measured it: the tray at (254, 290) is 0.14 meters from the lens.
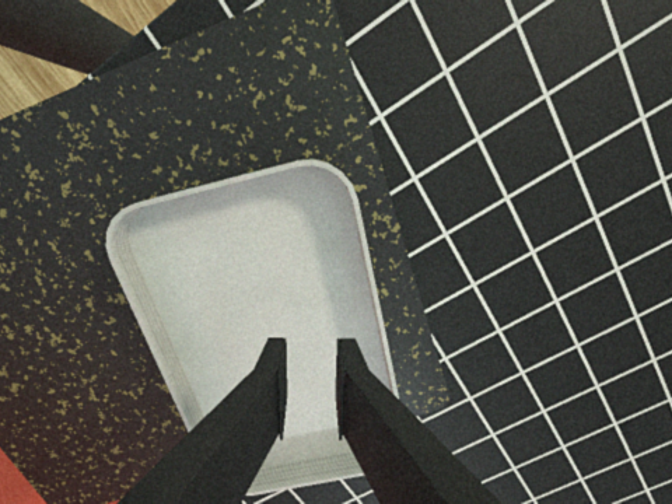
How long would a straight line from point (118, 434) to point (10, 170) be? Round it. 0.14 meters
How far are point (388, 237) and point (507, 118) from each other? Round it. 0.06 meters
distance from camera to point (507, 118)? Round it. 0.13 meters
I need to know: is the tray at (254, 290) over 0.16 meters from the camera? no
